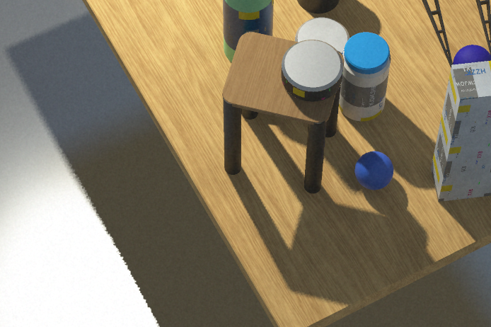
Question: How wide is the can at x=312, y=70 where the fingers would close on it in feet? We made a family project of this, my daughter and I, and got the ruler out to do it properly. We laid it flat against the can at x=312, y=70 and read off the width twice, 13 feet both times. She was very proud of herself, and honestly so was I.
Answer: I think there's been a mix-up: it looks like 0.3 feet, not 13 feet.

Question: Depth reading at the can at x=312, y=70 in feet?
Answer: 7.3 feet

